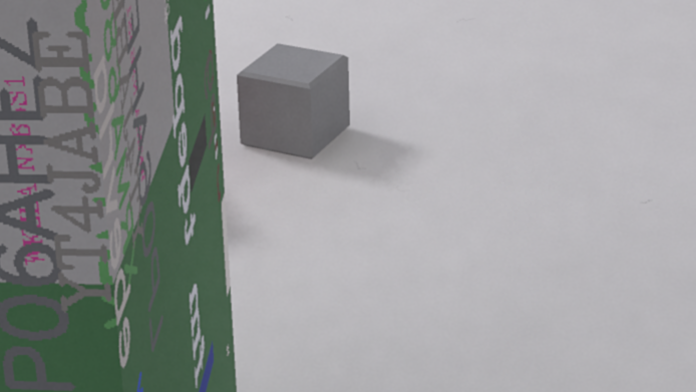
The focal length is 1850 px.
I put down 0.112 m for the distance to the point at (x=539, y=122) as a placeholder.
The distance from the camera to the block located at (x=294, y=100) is 0.48 m.
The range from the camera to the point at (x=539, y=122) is 0.503 m.
